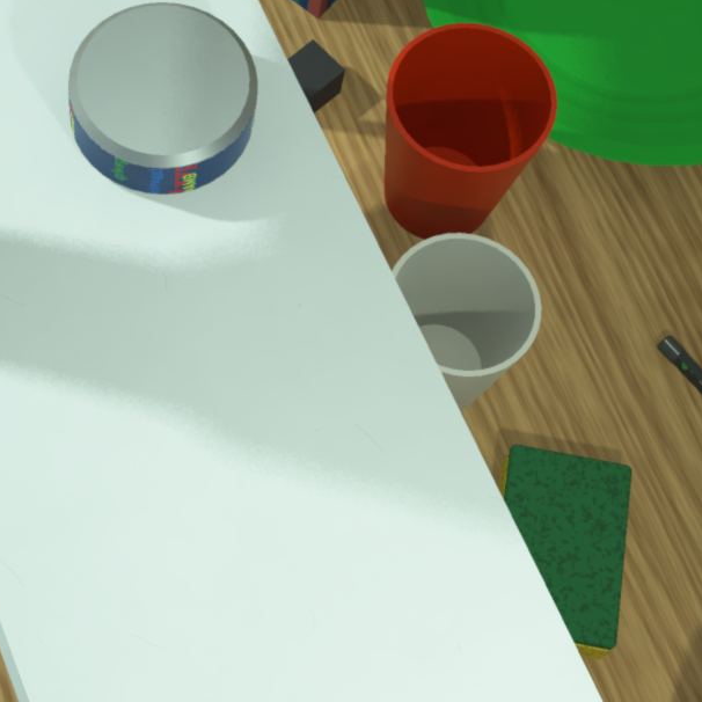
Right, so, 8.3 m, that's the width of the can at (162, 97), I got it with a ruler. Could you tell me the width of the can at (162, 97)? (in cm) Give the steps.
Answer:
8.3 m can't be right, so I'll go by the picture.
Distance ≈ 83.1 cm
Edge pixels: (68, 98), (256, 98)
Apparent size = 256 - 68 = 188 px
Focal length ≈ 1870 px
Physical size = distance × apparent size / focal length = 83.1 × 188 / 1870 = 8.4 cm
